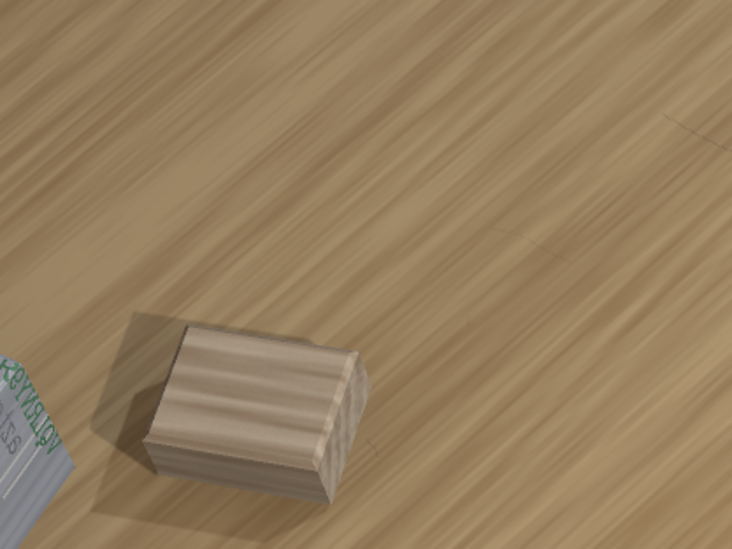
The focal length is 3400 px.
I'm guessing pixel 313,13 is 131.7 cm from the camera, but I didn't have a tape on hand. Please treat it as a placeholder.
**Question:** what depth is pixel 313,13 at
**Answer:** Close to 75.3 cm.

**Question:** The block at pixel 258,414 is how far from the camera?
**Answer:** That's 67.8 cm.

